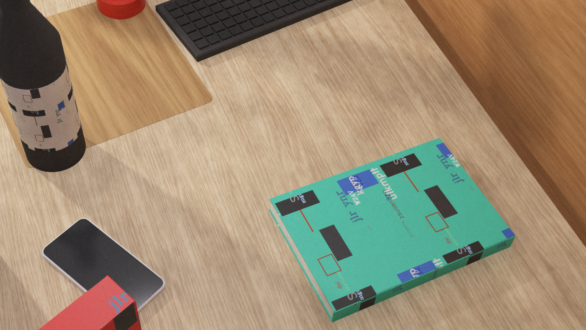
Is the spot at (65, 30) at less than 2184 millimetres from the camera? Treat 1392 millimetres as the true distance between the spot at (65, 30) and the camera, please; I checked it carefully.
Yep
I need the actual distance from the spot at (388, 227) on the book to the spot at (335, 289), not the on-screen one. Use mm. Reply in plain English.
Straight-line distance, the spot at (388, 227) on the book to the spot at (335, 289): 131 millimetres.
